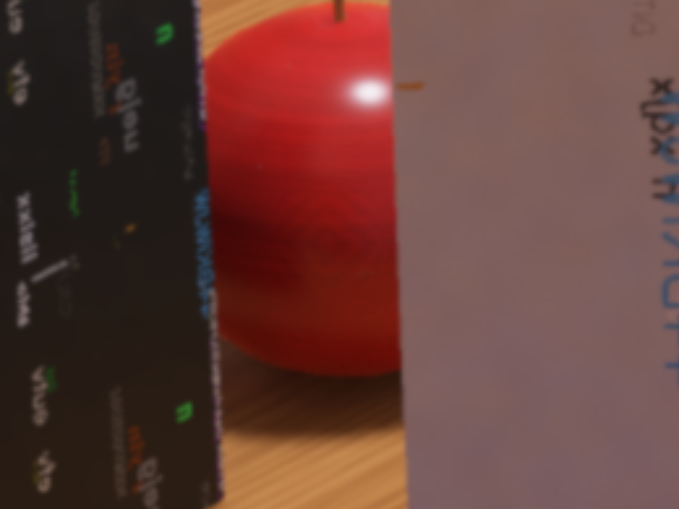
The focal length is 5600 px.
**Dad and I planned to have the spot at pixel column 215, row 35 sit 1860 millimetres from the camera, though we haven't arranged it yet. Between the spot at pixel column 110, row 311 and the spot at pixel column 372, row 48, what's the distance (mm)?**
103

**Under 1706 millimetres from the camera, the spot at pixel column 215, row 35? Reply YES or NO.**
YES

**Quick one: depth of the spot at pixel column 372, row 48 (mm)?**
1176

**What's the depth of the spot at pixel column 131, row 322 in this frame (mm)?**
1112

